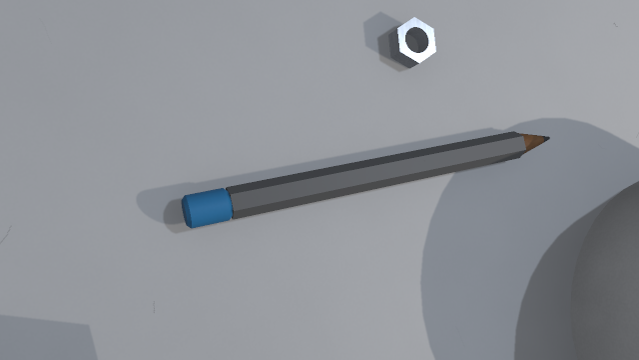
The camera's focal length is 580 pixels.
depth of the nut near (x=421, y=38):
18.7 cm
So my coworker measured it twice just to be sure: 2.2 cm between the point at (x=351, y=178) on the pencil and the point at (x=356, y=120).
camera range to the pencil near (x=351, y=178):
17.3 cm
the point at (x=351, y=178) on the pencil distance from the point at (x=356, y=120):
2.2 cm
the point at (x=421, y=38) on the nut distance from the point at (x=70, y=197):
11.8 cm
